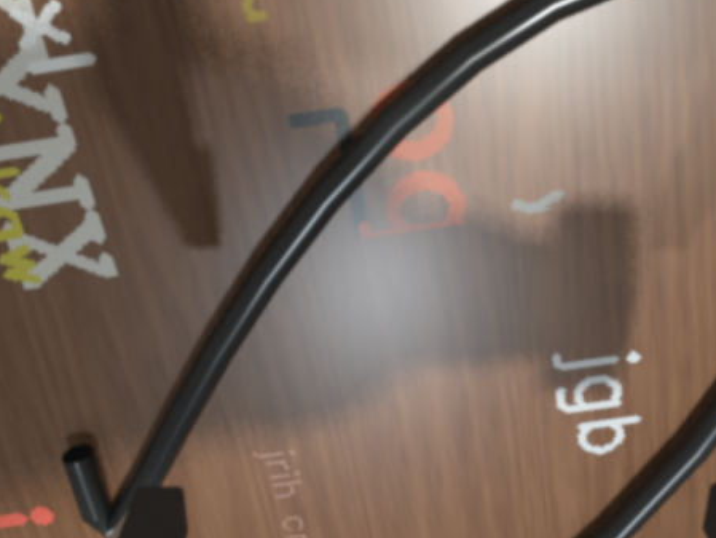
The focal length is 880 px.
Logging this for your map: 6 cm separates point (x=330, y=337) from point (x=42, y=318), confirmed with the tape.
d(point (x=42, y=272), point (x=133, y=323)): 2 cm
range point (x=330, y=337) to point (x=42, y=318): 6 cm
